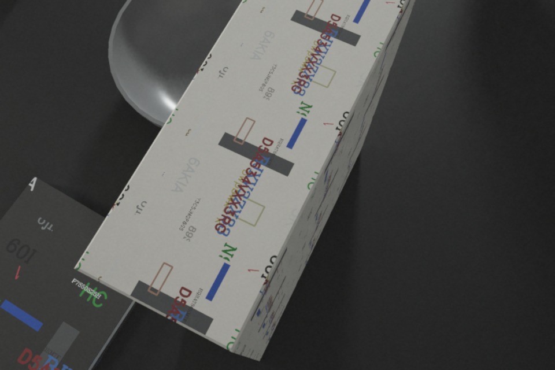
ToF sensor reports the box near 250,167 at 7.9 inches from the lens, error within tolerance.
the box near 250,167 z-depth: 7.9 inches
